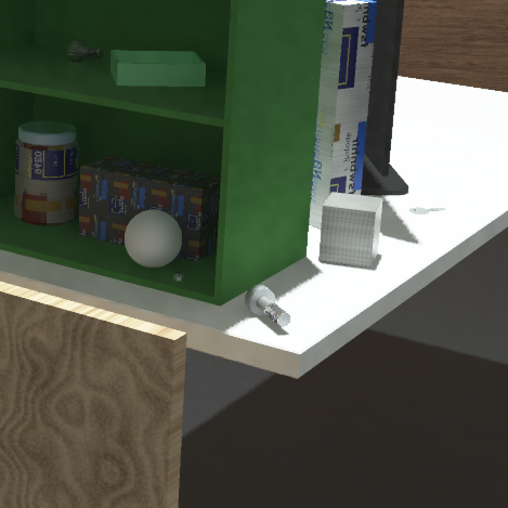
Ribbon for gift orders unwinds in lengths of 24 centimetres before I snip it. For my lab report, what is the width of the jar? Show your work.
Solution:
Depth ≈ 172.9 cm
Opposite edges: (15, 173), (77, 173)
Apparent size = 77 - 15 = 62 px
Focal length ≈ 1390 px
True size = depth * apparent size / focal length = 172.9 * 62 / 1390 = 7.7 cm
